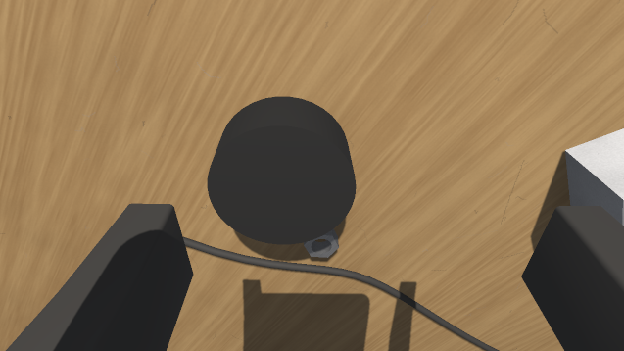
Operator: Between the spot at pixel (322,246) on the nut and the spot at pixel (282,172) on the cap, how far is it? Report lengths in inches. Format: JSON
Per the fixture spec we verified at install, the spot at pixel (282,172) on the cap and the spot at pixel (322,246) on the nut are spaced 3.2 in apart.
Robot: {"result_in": 3.2}
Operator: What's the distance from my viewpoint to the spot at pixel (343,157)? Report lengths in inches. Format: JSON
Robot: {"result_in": 6}
